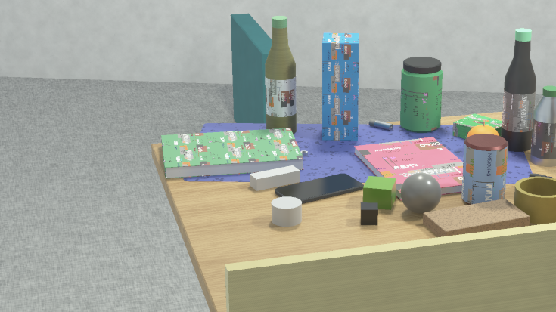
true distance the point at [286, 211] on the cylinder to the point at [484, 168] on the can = 0.34 metres
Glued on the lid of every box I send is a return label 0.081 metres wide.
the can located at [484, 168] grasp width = 0.07 metres
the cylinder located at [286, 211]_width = 0.05 metres
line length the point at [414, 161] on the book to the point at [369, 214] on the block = 0.26 metres
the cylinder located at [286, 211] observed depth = 1.82 metres
